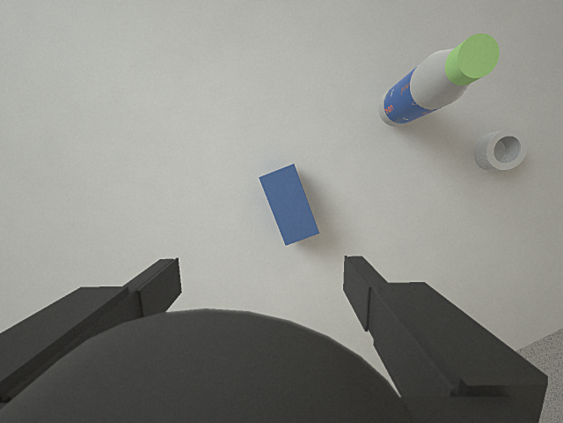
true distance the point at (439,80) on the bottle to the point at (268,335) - 23.6 cm
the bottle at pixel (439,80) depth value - 18.1 cm
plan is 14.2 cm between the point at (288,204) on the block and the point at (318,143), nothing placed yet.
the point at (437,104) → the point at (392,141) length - 8.5 cm
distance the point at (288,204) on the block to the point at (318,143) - 9.5 cm
